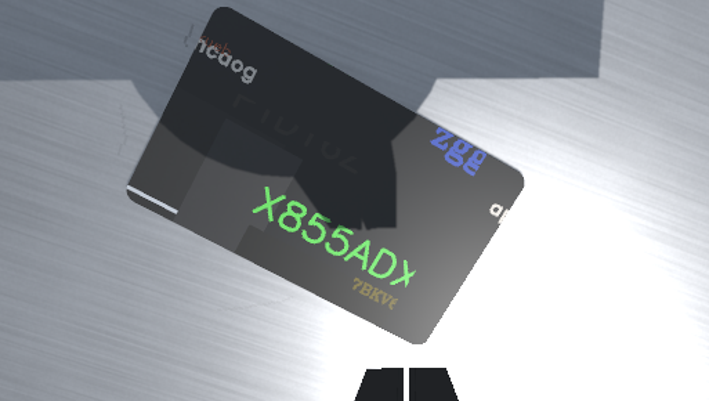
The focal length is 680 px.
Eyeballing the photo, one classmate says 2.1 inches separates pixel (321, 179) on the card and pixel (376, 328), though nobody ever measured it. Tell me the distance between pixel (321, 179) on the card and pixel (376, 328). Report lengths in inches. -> Straight line: 1.7 inches.
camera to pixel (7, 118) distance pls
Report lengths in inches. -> 6.8 inches from the camera.
